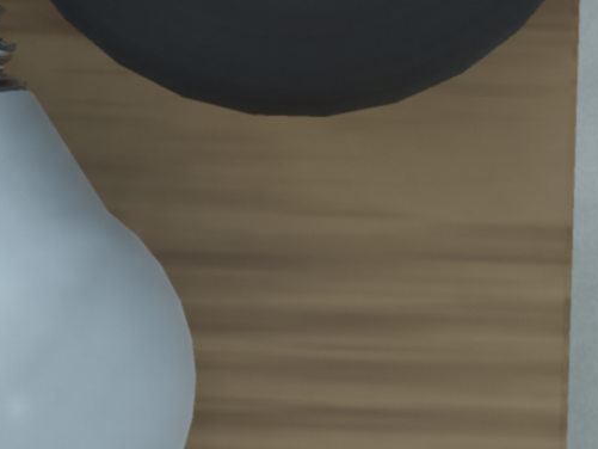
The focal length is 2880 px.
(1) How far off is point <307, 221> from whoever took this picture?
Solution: 32.5 centimeters
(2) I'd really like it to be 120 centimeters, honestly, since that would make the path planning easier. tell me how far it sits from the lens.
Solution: 32.5 centimeters
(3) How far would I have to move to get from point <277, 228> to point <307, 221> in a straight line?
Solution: 0.3 centimeters
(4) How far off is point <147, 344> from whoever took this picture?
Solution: 29 centimeters
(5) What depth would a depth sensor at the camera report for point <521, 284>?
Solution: 32.5 centimeters
